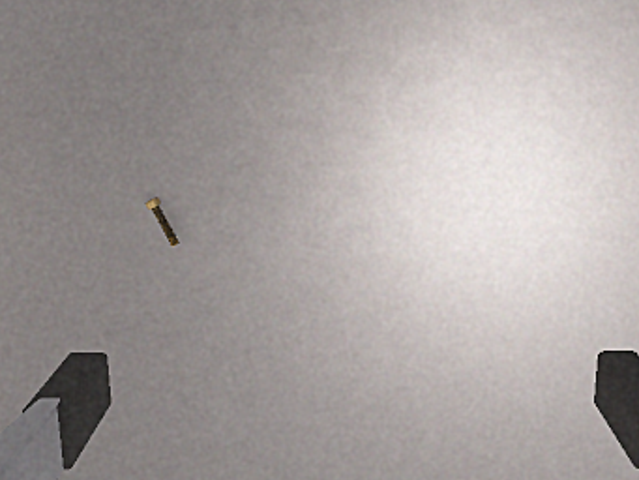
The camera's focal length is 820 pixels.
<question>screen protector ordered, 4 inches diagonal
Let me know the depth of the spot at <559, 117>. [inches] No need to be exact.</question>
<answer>10 inches</answer>
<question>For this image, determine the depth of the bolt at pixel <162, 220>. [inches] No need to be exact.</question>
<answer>10 inches</answer>
